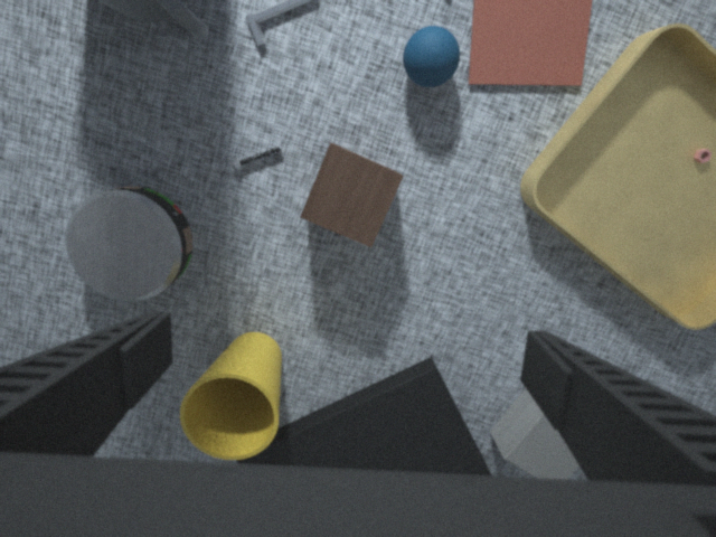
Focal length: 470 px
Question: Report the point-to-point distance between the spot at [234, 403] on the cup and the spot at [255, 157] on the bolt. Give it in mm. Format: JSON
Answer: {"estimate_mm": 195}

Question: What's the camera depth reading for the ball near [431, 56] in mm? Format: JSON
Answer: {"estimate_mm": 311}

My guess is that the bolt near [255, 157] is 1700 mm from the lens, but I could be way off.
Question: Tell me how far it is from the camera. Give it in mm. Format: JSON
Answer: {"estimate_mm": 359}

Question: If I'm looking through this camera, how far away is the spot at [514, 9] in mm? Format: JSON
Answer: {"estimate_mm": 337}

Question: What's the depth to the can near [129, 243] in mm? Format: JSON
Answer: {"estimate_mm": 344}

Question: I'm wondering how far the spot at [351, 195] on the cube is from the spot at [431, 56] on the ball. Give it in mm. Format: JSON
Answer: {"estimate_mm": 105}

